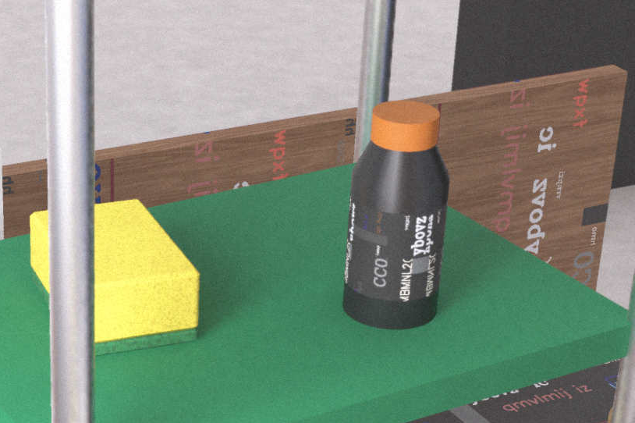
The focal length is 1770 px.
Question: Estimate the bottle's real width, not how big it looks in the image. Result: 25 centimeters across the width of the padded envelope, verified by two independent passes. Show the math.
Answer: Distance ≈ 80.8 cm
Edges: (349, 210), (445, 219)
Size in the image = sqrt((445 - 349)^2 + (219 - 210)^2) = 96 px
True size = distance * size in the image / focal length = 80.8 * 96 / 1770 = 4.4 cm
